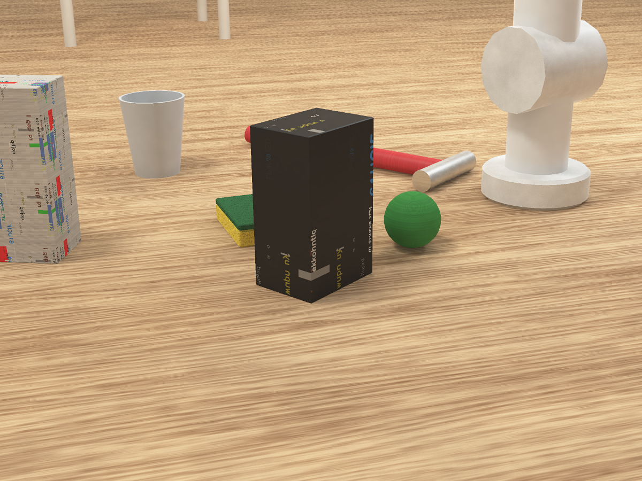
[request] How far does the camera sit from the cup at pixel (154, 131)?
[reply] Around 1114 millimetres.
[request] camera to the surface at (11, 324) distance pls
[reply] 751 millimetres.
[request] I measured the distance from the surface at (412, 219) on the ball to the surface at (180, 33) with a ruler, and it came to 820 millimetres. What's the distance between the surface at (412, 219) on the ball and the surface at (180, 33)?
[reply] No need to estimate: it's 820 millimetres.
